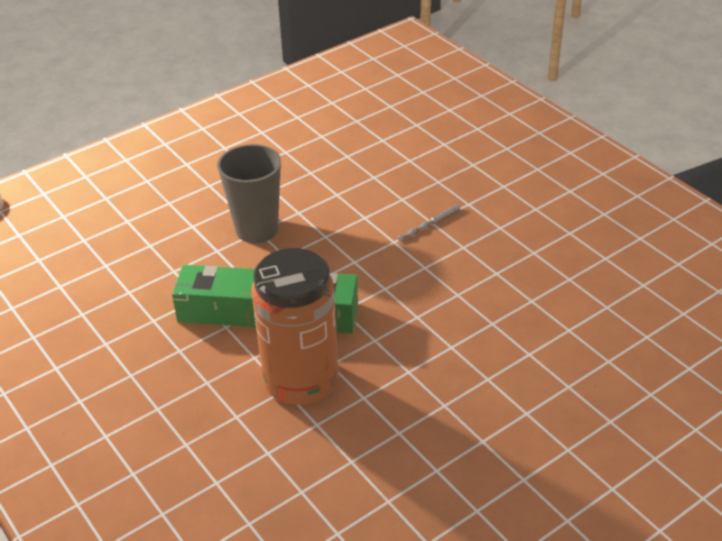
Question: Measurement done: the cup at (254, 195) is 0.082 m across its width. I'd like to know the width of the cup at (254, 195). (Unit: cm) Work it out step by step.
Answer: True size ~ 8.2 cm (your figure)
No estimate is needed, so the answer is 8.2 cm.
